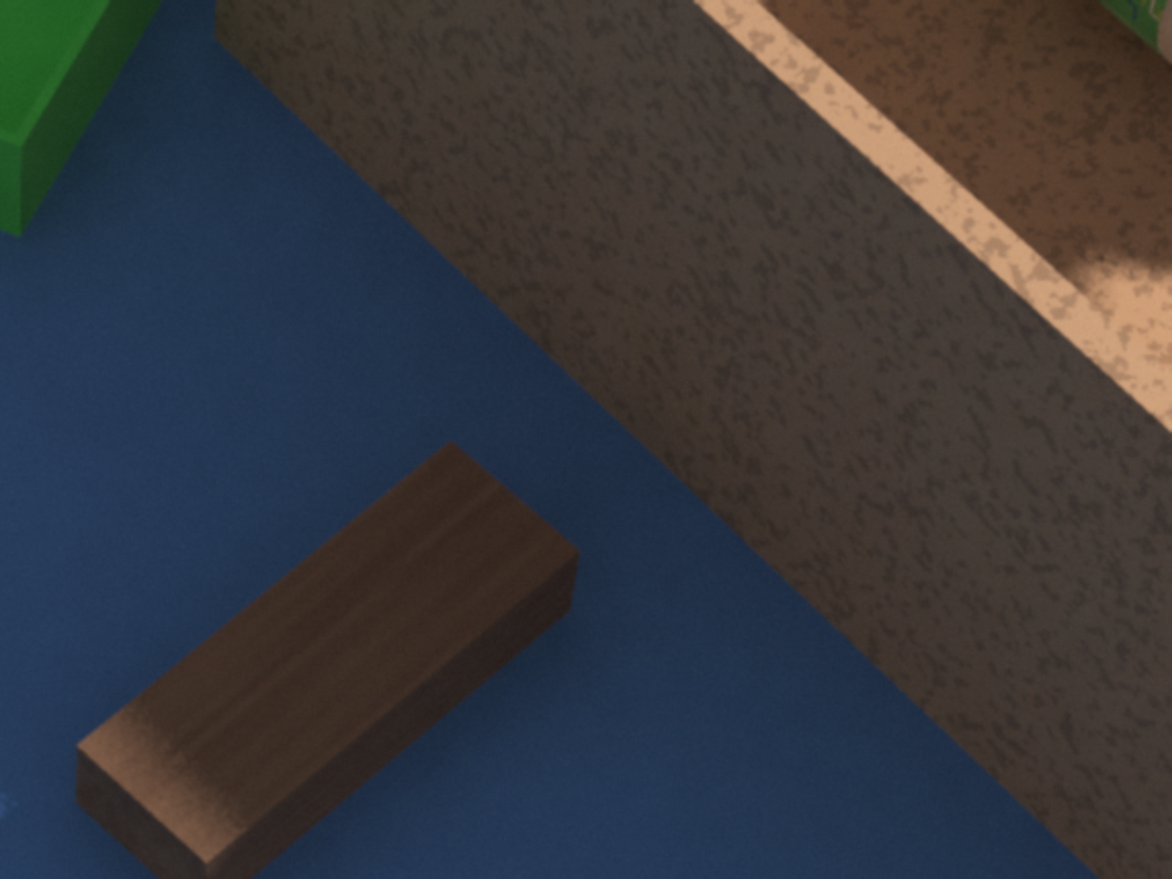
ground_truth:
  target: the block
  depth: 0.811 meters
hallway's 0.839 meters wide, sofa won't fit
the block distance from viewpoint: 0.811 meters
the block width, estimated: 0.03 meters
